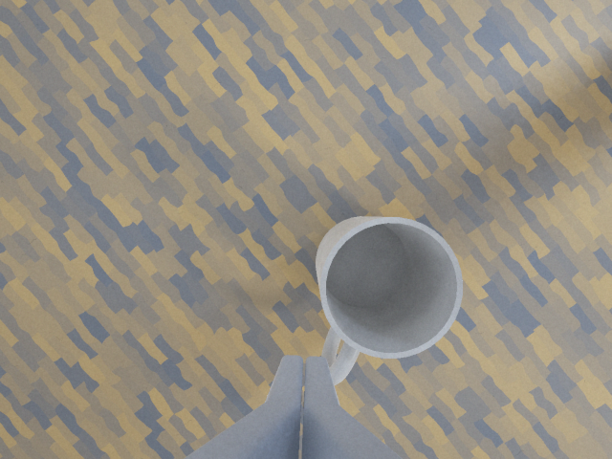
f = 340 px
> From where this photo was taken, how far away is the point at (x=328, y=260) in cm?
17.3
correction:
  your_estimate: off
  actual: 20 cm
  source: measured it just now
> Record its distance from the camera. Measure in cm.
20
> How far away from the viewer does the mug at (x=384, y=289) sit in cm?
30
